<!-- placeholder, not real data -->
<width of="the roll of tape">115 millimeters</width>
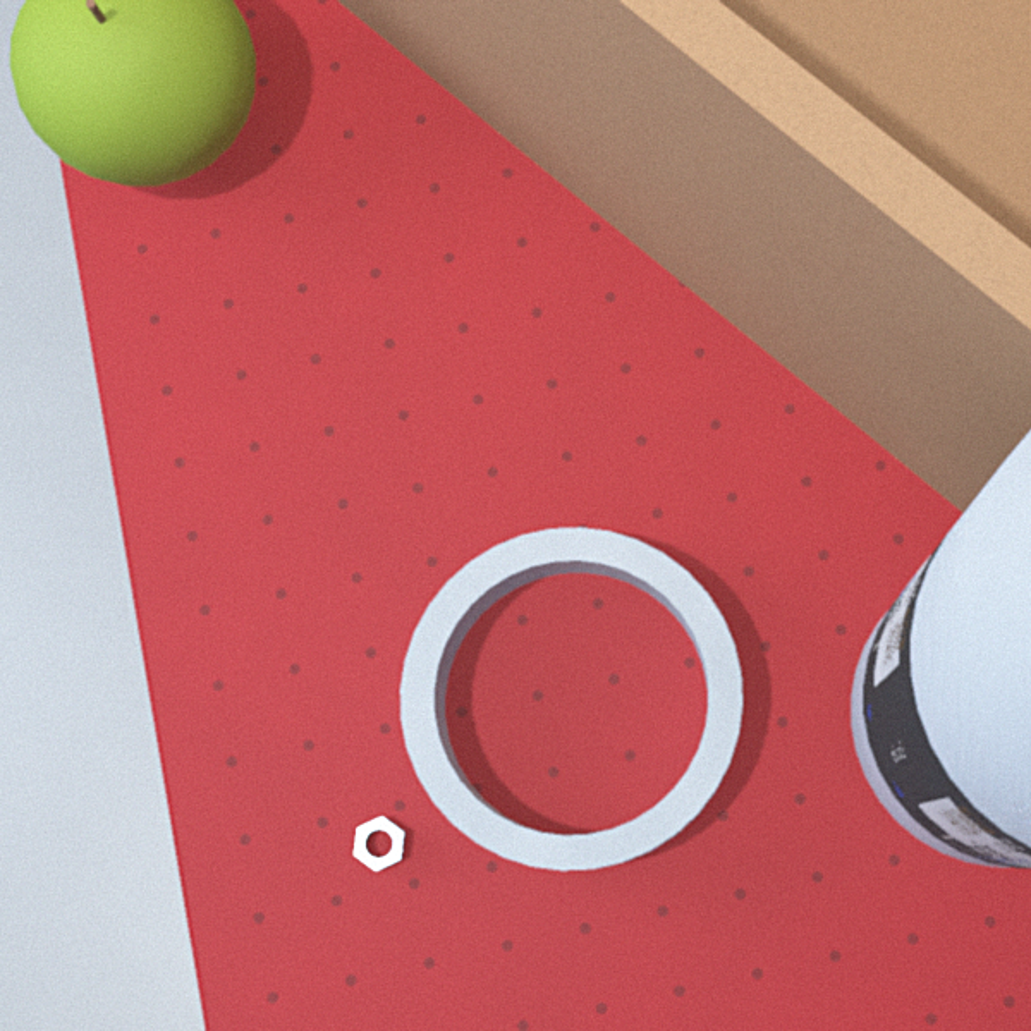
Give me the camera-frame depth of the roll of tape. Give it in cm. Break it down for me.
True size ≈ 9.4 cm
Edges: (401, 698), (741, 698)
Size in pixels = 741 − 401 = 340 px
Focal length ≈ 1920 px
Depth = focal length × true size ÷ size in pixels = 1920 × 9.4 ÷ 340 = 53.1 cm
